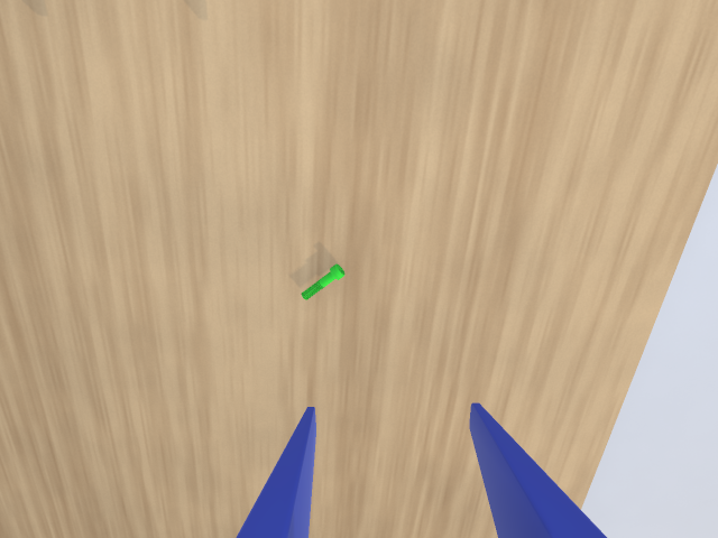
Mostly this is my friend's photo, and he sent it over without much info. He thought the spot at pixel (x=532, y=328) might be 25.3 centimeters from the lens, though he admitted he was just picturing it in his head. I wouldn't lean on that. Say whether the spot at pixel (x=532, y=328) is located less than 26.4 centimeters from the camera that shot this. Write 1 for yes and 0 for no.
1
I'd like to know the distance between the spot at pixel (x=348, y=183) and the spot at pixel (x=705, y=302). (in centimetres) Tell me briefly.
Just about 16.6 centimeters.
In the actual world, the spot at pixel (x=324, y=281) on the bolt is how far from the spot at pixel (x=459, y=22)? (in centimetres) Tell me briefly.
It comes to 10.8 centimeters.
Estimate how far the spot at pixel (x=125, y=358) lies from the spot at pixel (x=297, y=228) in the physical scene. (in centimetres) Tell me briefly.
Just about 10.7 centimeters.
